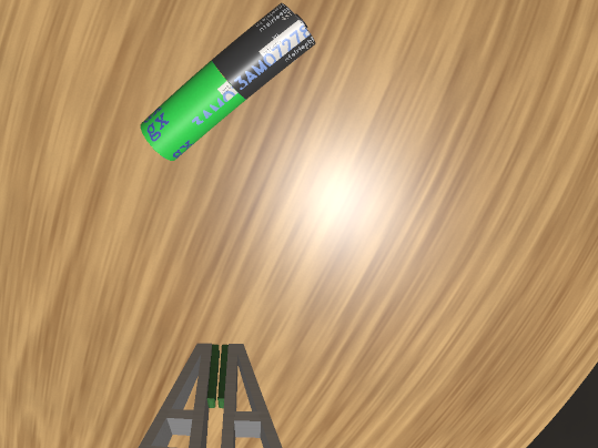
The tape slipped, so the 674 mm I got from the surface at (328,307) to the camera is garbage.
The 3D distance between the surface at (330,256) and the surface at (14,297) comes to 155 mm.
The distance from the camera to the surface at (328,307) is 177 mm.
